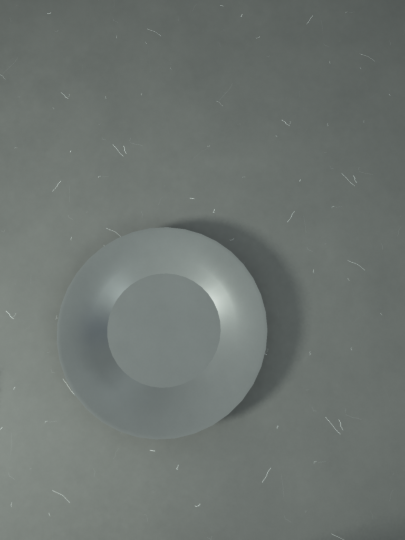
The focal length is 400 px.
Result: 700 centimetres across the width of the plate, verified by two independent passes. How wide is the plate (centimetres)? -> 700 centimetres can't be right. It looks like about 17 centimetres.
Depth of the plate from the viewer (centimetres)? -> 34 centimetres
